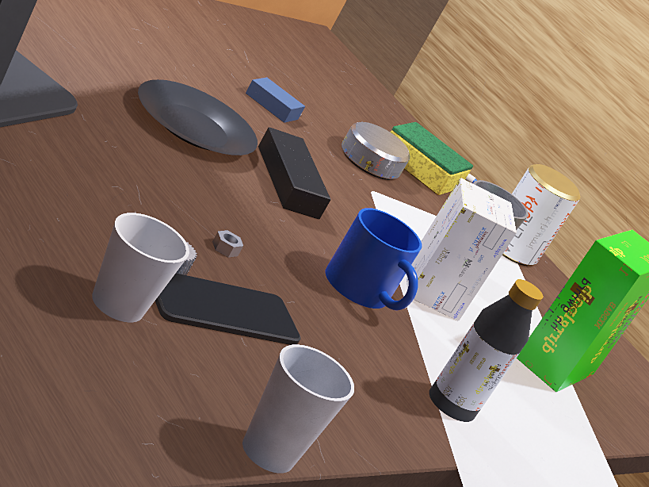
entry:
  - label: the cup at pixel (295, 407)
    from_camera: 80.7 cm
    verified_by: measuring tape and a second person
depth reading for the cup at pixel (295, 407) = 80.7 cm.
